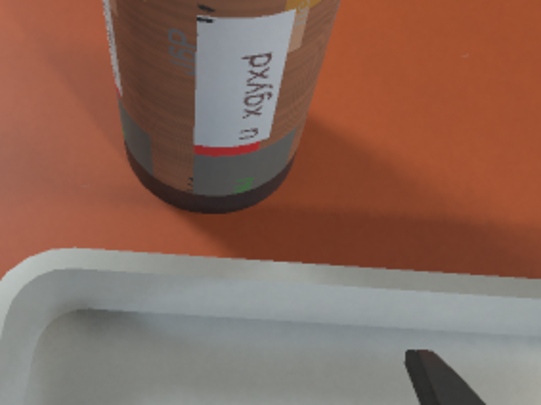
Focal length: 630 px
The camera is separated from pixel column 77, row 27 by 274 millimeters.
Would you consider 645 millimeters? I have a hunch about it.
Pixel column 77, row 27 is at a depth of 274 millimeters.
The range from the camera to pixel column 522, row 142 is 273 millimeters.
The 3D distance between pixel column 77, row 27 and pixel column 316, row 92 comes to 109 millimeters.
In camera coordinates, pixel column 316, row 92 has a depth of 273 millimeters.
